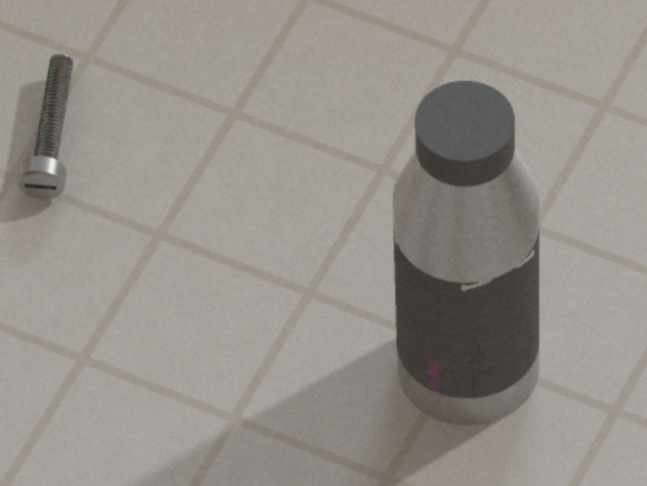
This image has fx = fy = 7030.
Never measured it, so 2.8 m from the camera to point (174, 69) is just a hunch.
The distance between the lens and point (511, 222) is 2.12 m.
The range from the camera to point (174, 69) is 2.28 m.
